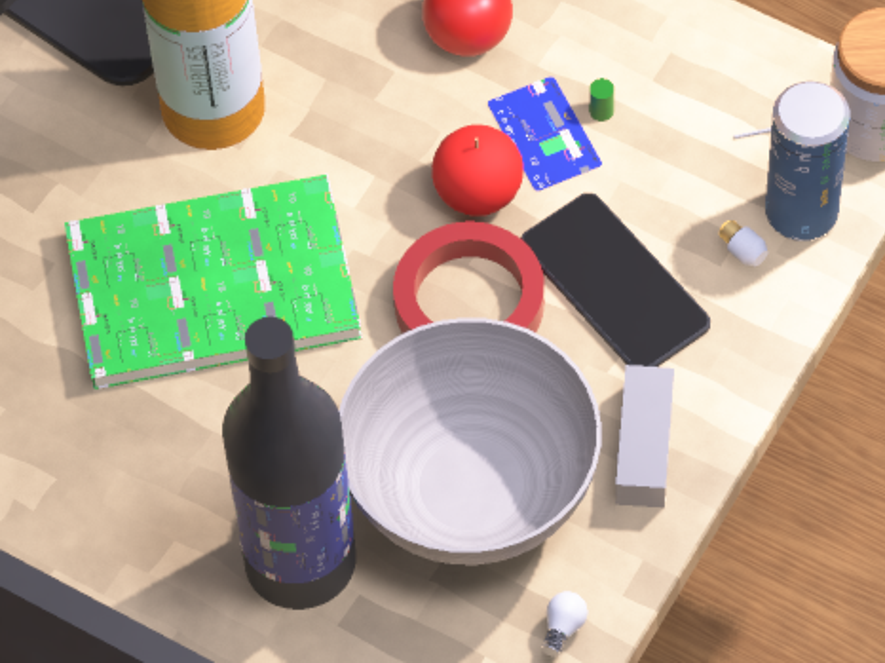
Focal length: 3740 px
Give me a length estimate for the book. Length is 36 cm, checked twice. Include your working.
True size = 36.0 cm (your figure)
Answer: 36.0 cm
